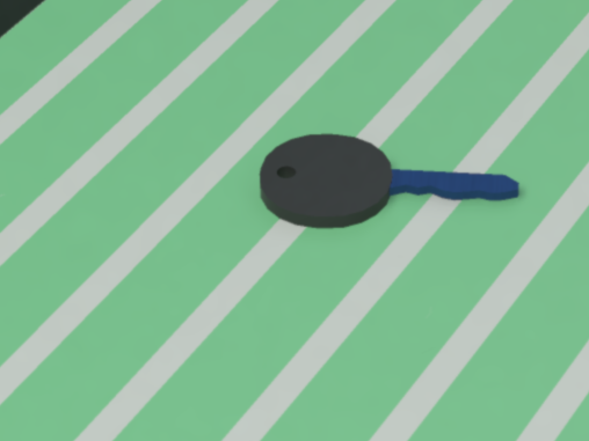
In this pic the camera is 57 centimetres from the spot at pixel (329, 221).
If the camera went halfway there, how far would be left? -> 28.5 centimetres
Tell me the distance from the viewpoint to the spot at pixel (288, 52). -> 62.8 centimetres
